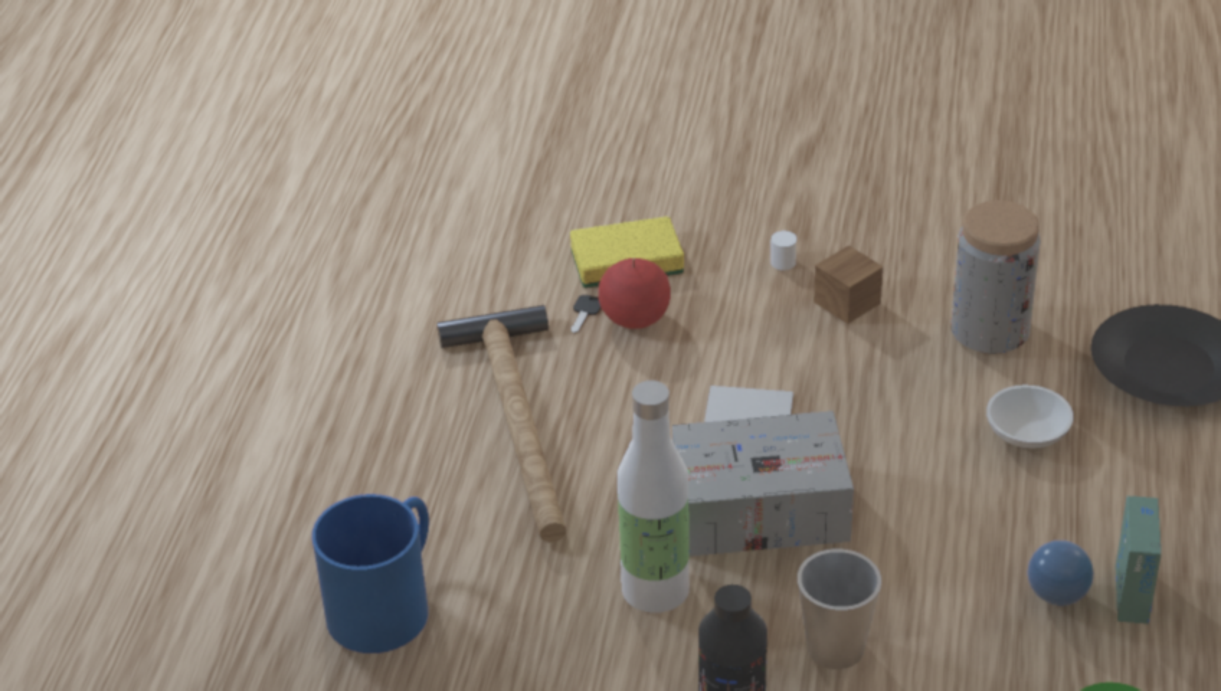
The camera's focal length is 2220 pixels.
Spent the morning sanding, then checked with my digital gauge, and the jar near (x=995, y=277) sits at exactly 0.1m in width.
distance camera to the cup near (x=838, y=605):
2.47m
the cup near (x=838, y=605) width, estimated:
0.08m
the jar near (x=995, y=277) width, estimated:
0.1m
